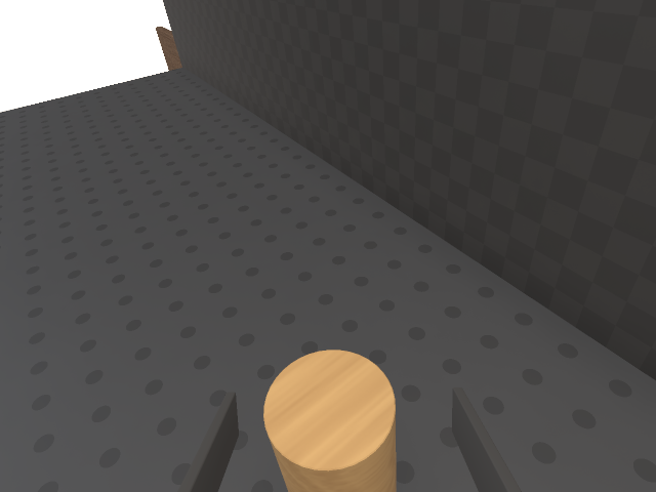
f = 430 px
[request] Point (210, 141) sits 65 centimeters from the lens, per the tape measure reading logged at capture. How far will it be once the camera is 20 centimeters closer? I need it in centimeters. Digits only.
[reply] 45
